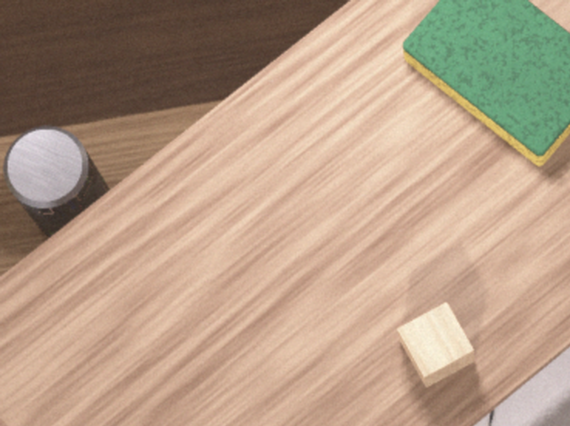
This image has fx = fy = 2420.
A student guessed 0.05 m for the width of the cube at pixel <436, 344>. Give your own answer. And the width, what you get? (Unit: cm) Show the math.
Depth ~ 139.1 cm
Edge pixels: (410, 359), (461, 330)
Apparent span = sqrt((461 - 410)**2 + (359 - 330)**2) = 59 px
Actual span = depth * apparent span / focal length = 139.1 * 59 / 2420 = 3.4 cm
